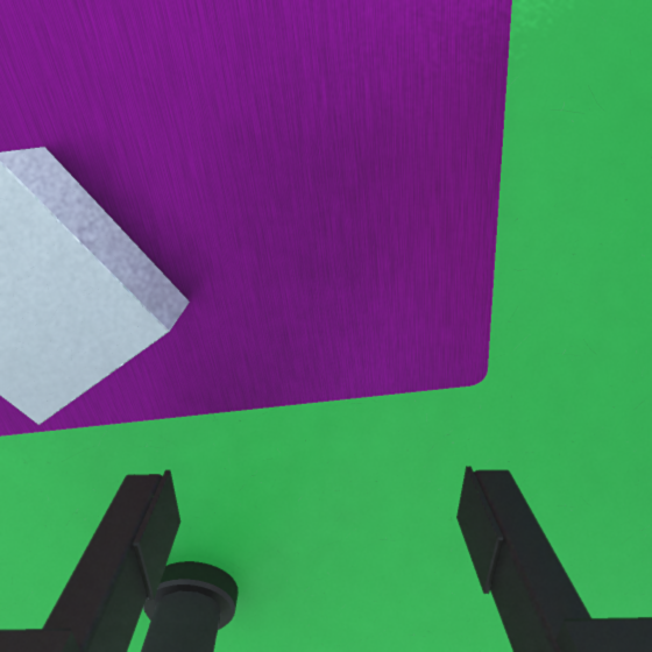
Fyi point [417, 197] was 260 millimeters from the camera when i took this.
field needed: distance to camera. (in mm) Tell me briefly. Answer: The depth is 260 millimeters.
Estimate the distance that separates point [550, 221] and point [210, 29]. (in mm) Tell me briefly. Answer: I get 226 millimeters.
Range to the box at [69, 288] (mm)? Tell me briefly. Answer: That's 234 millimeters.
